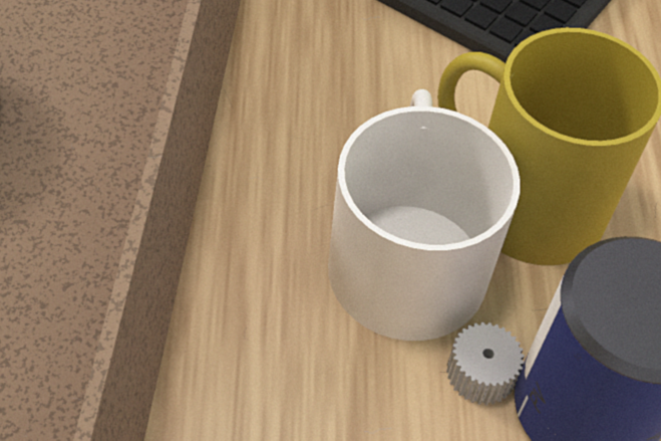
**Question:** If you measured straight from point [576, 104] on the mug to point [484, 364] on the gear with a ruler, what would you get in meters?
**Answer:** 0.164 m.

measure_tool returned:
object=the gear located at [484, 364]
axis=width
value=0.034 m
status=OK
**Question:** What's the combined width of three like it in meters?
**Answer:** 0.102 m.

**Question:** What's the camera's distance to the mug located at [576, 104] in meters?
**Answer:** 0.57 m.

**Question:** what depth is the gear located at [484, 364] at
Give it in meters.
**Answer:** 0.512 m.

